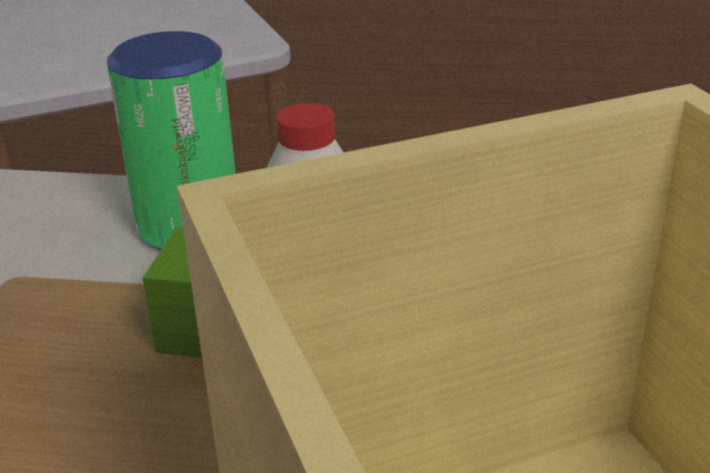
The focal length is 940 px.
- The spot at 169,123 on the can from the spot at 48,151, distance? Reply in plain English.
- As the crow flies, the spot at 169,123 on the can to the spot at 48,151 is 163.7 cm.
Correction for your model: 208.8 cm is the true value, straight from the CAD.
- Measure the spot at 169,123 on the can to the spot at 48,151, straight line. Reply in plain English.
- Measured in 3D, the distance from the spot at 169,123 on the can to the spot at 48,151 is 208.8 cm.
